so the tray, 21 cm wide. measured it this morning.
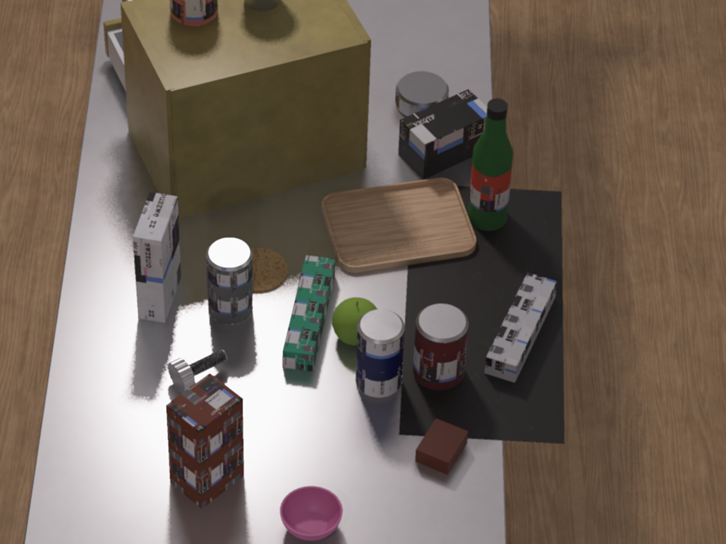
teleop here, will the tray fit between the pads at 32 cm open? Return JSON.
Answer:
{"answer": true}
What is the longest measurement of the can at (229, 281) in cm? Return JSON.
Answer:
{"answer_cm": 13}
